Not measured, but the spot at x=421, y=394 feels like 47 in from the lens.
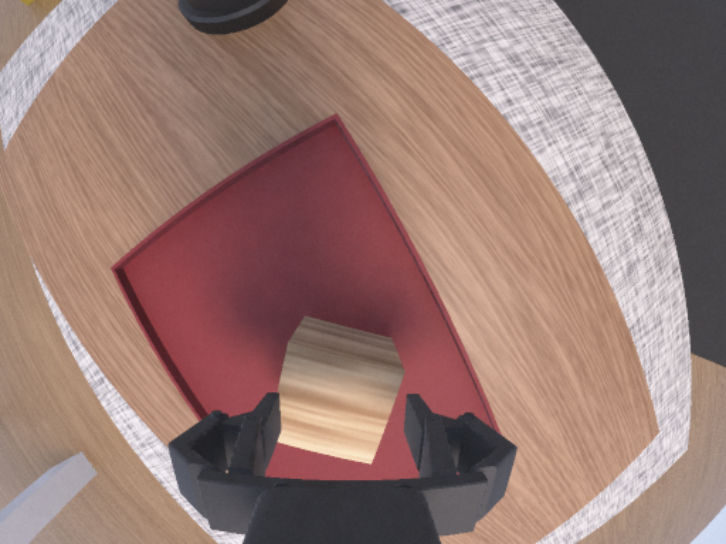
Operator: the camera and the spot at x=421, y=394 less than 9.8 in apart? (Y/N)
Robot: Y
